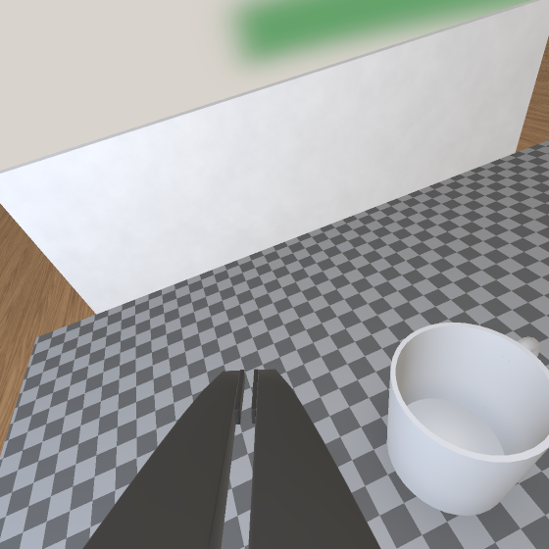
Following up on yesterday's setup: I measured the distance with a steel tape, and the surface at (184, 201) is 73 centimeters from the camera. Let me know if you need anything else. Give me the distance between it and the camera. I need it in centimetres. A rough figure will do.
73
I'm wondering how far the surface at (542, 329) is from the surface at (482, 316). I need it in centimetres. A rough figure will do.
6
